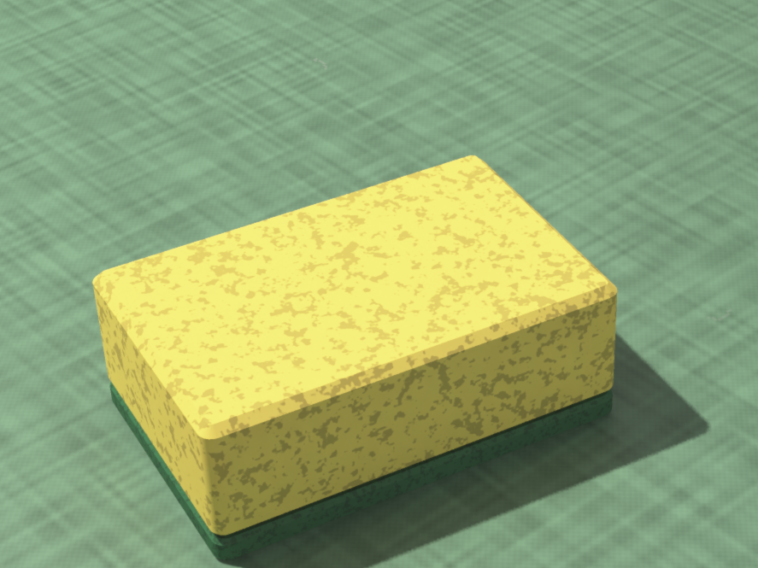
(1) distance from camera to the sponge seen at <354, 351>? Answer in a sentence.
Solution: It's roughly 389 mm from the lens.
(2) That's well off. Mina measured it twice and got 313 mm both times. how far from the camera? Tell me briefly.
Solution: Based on your figure, 313 mm.
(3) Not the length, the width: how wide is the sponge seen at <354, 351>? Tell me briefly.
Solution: 55 mm
